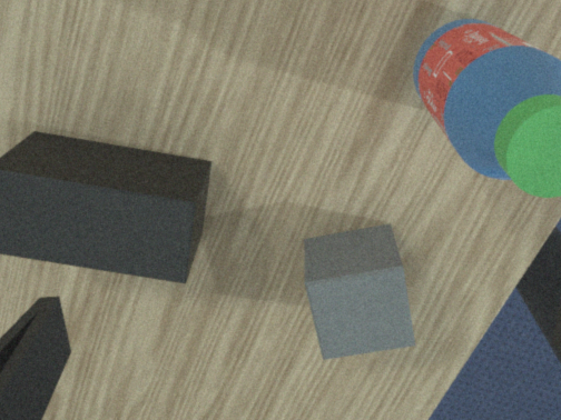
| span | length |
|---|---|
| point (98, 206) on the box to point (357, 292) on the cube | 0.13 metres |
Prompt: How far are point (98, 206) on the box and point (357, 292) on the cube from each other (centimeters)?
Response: 13 cm

